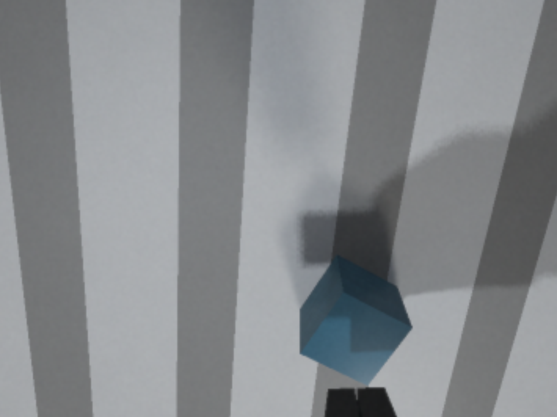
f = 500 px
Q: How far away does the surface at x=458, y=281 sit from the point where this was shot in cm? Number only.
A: 16.7
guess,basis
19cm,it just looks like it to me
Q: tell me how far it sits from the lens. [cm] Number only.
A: 16.7
